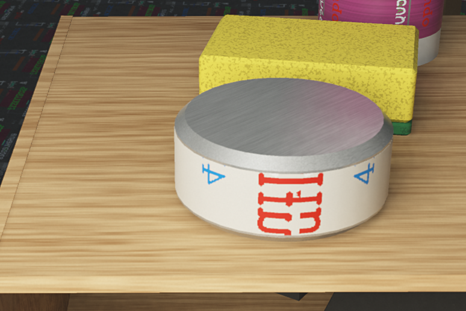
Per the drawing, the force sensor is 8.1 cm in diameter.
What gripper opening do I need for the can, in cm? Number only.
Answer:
8.2
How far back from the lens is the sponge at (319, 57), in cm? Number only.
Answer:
47.7
